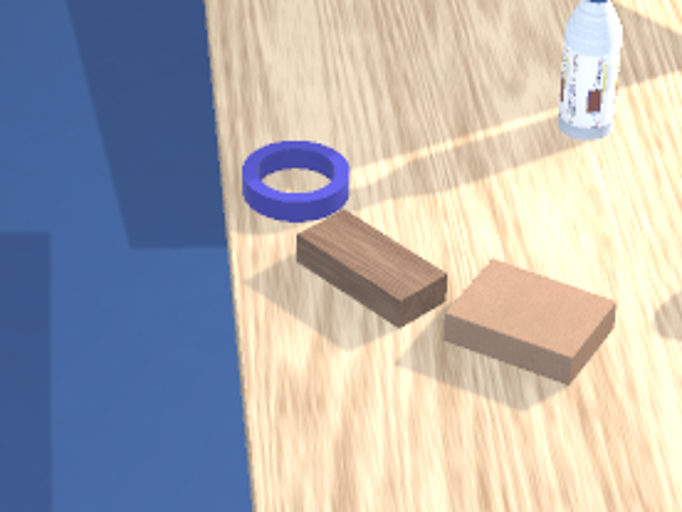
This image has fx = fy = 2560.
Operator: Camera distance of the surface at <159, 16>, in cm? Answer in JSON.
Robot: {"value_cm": 418}
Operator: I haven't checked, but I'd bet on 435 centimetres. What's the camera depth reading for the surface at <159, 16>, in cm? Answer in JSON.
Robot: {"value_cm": 418}
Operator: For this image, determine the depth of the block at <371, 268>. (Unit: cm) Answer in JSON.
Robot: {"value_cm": 236}
